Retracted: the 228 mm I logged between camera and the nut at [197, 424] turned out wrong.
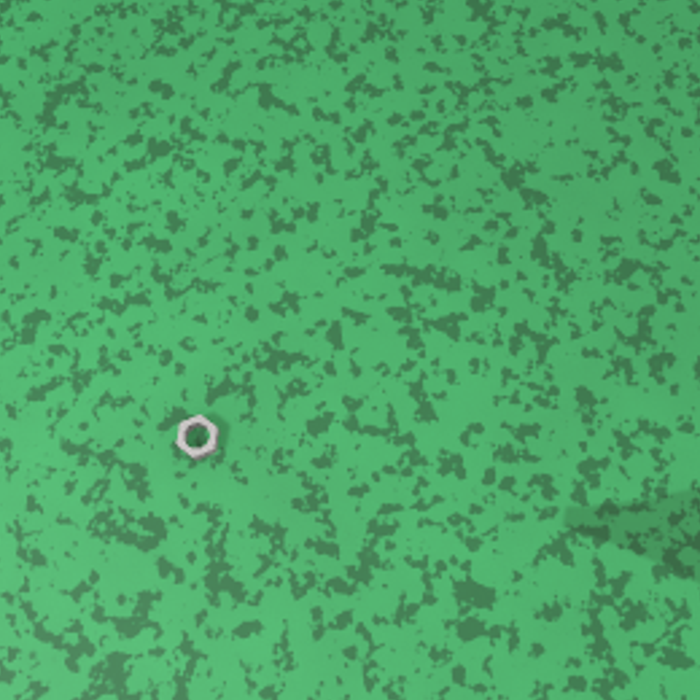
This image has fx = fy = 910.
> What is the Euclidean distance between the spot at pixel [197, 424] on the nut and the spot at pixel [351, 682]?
97 mm
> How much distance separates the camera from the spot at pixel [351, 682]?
292 mm
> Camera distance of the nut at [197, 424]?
308 mm
